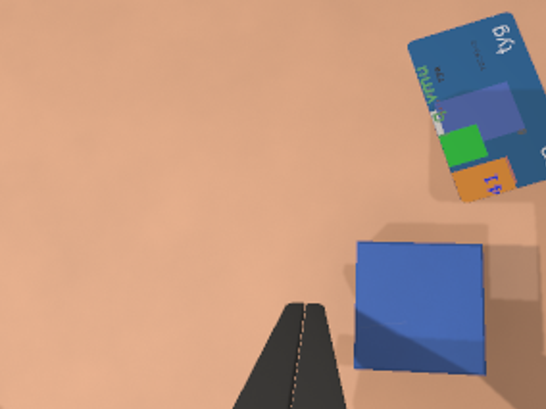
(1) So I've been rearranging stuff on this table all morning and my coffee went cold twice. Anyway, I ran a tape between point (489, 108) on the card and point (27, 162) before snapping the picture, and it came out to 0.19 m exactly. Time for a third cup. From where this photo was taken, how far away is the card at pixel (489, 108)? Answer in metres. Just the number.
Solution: 0.142
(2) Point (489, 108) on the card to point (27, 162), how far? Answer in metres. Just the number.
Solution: 0.19
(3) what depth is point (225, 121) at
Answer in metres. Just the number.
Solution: 0.168
